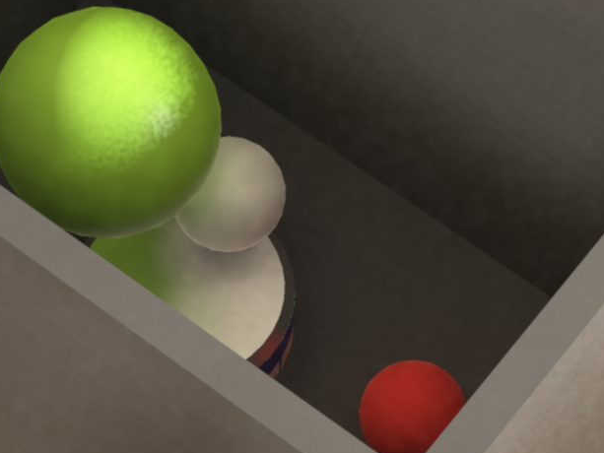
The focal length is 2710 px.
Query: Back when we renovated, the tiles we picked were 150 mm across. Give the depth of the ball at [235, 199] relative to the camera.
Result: Approx. 987 mm
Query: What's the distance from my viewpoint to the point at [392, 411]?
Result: Approx. 990 mm
